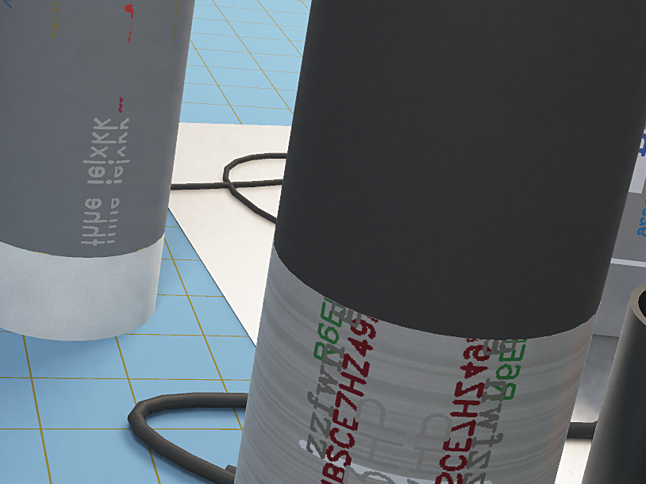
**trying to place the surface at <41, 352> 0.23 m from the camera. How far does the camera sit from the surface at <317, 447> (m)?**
0.388

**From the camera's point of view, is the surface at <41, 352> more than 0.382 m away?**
yes

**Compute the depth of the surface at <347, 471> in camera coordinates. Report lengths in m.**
0.385

